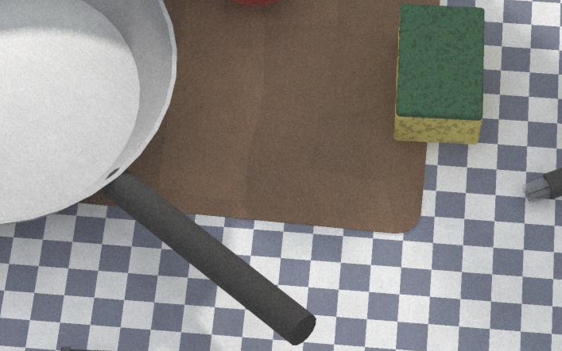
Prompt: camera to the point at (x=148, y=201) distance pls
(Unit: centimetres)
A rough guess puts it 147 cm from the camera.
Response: approximately 125 cm

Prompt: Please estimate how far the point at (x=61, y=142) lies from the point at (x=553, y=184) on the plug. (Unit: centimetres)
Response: approximately 32 cm

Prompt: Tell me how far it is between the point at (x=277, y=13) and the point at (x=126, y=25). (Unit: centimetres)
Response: approximately 10 cm

